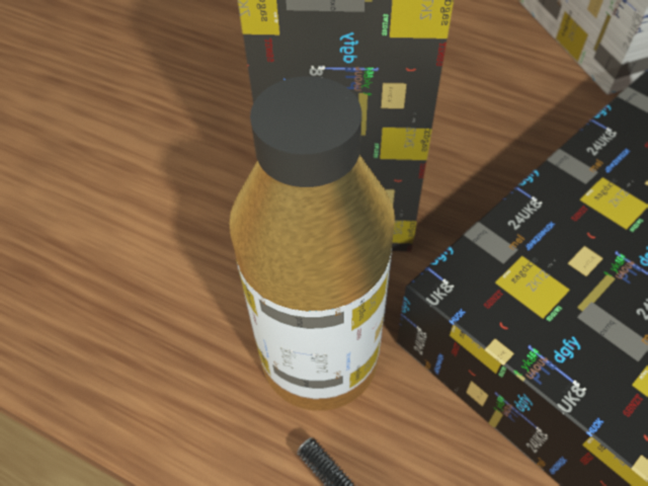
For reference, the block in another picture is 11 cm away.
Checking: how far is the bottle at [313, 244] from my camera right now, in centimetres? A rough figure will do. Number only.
18
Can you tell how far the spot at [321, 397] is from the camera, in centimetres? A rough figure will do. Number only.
26
